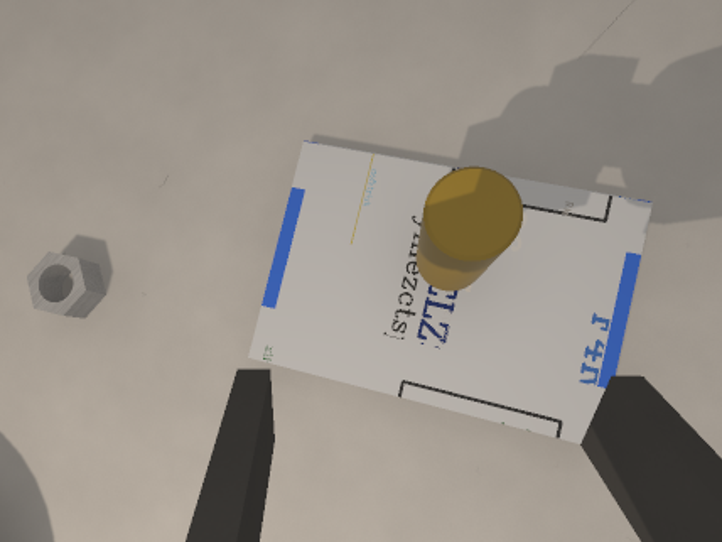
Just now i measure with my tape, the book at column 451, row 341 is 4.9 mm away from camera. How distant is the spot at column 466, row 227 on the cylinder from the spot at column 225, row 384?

About 152 mm.

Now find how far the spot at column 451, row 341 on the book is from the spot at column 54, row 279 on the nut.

About 221 mm.

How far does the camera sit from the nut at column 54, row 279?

About 242 mm.

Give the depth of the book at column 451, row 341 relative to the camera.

That 4.9 mm doesn't fit this picture. I'd estimate 215 mm.

